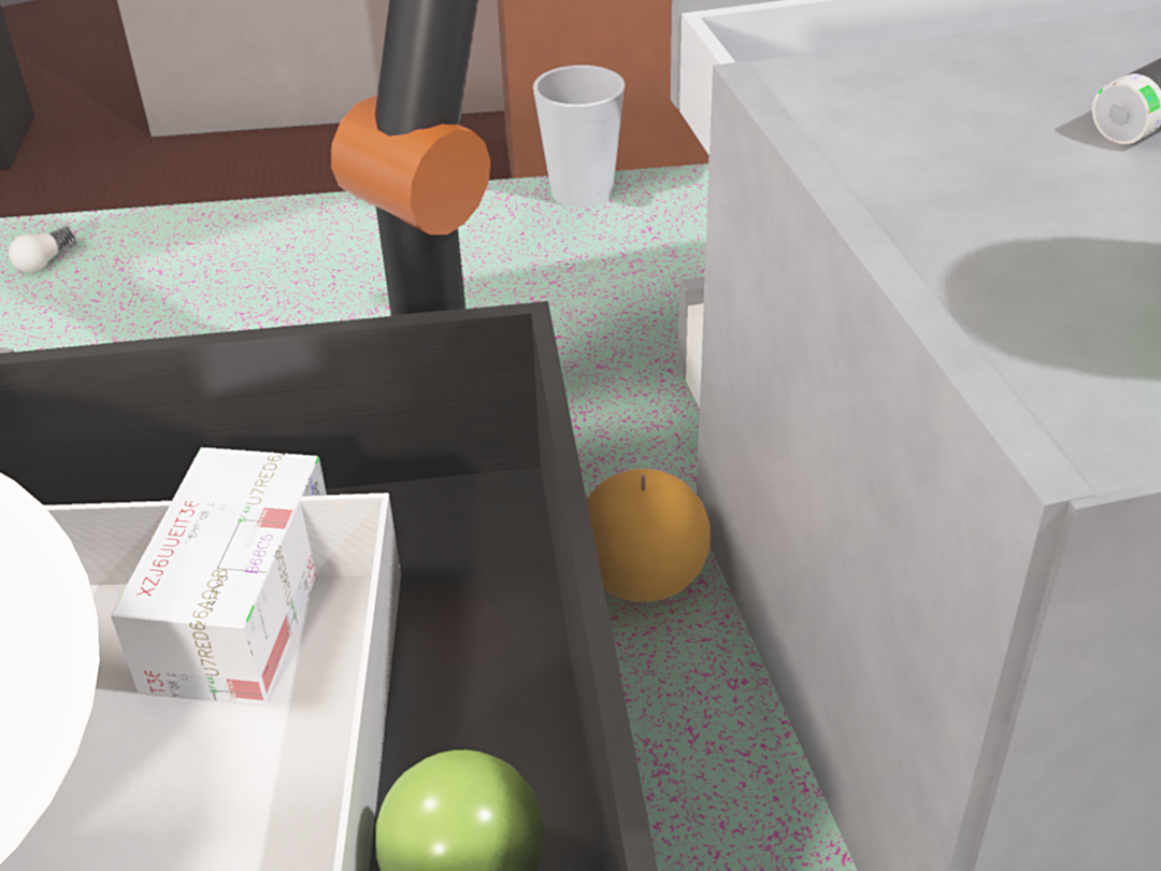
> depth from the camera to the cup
About 40.5 inches.
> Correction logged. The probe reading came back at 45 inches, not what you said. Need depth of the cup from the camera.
45 inches.
